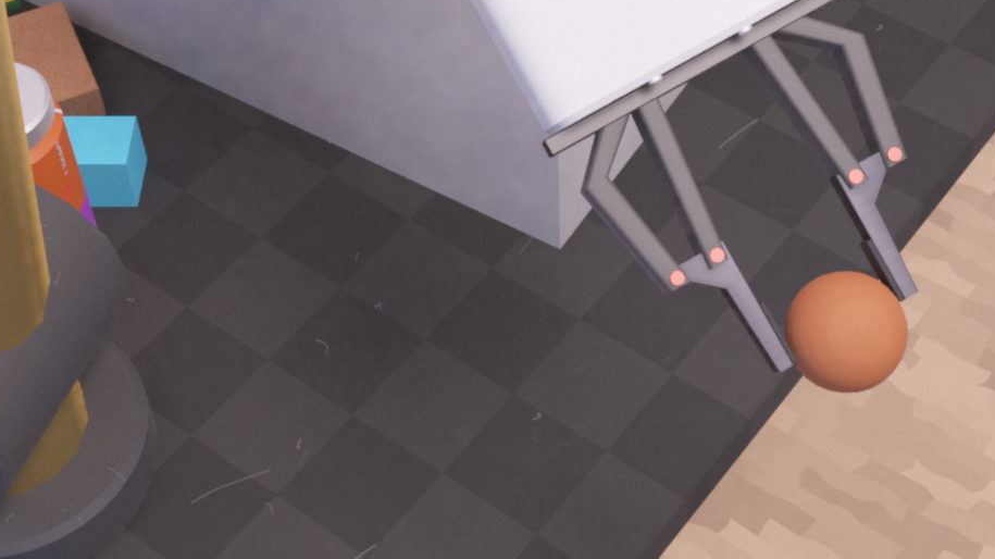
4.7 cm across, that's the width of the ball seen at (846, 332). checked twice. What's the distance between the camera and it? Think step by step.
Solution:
Actual span = 4.7 cm (your figure)
Edge pixels: (802, 289), (888, 375)
Span in pixels = √((888 - 802)² + (375 - 289)²) = 122 px
Focal length ≈ 1900 px
Distance from the camera = focal length · actual span / span in pixels = 1900 · 4.7 / 122 = 73.2 cm
